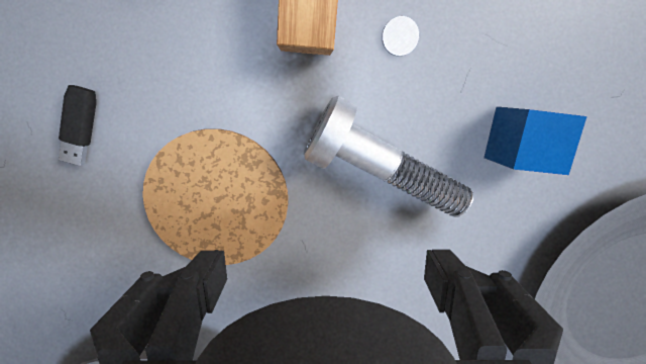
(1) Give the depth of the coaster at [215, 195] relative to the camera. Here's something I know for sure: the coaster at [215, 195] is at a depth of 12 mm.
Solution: About 204 mm, going by the photo. Is 12 mm a typo?
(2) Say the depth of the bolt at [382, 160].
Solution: 178 mm.
